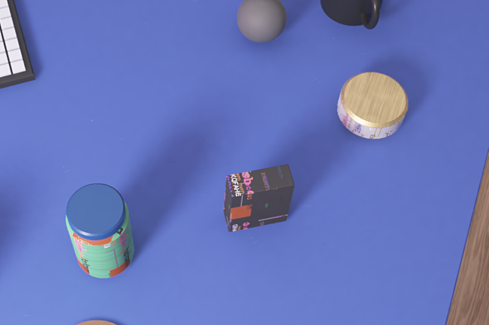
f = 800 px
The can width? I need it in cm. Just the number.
8.4
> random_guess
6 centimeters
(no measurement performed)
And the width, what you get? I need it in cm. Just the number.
8.4
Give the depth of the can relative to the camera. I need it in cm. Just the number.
99.3
